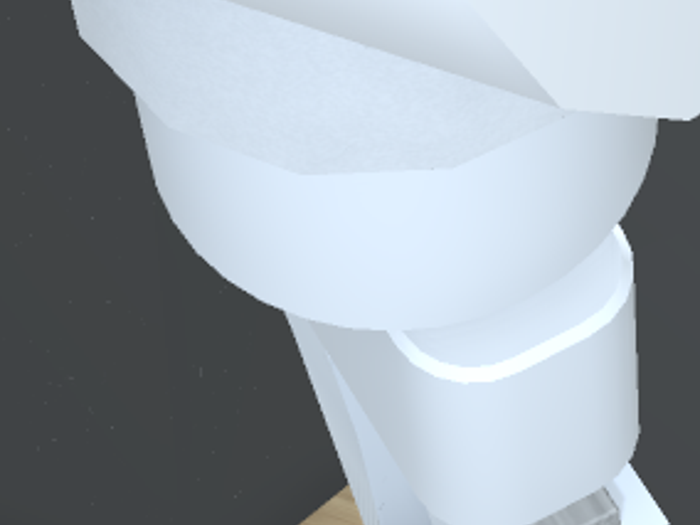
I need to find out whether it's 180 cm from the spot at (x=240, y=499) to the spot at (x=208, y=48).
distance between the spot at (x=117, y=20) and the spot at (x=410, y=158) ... 3.9 cm
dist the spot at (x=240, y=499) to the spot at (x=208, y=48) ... 203.2 cm
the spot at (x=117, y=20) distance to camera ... 45.8 cm
